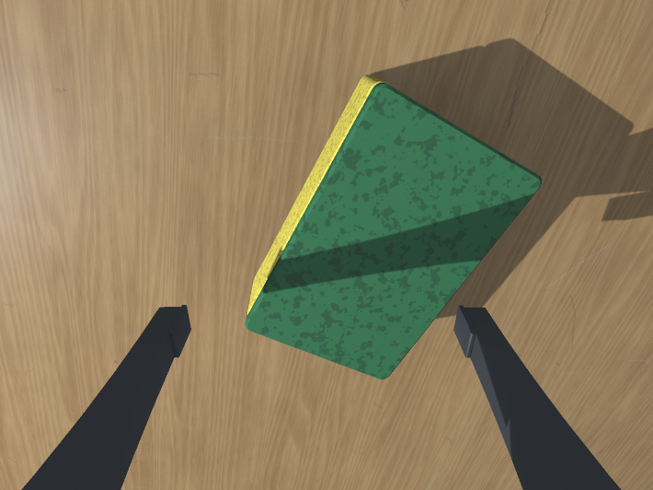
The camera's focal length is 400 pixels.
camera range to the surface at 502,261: 194 mm
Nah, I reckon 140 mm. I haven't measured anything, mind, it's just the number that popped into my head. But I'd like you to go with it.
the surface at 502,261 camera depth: 194 mm
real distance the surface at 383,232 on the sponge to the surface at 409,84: 59 mm
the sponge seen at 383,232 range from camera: 143 mm
